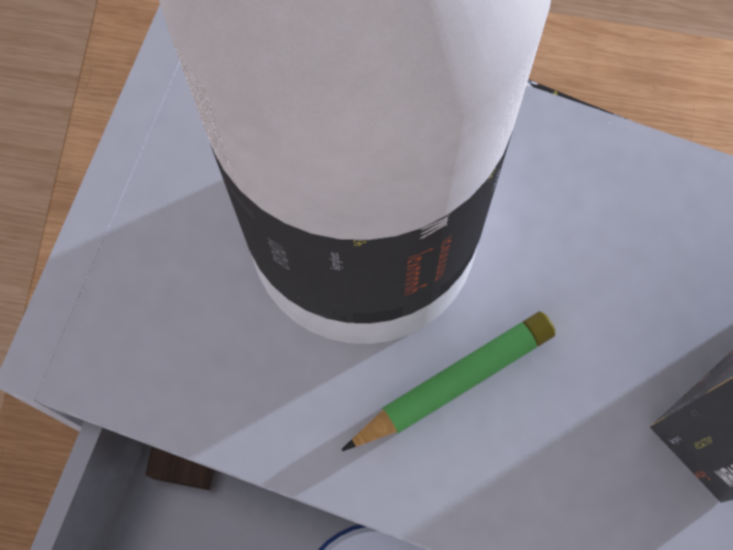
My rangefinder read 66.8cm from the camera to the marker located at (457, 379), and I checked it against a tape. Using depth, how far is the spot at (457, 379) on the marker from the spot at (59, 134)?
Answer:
I get 226.5cm.
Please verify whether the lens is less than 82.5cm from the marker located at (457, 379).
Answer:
yes
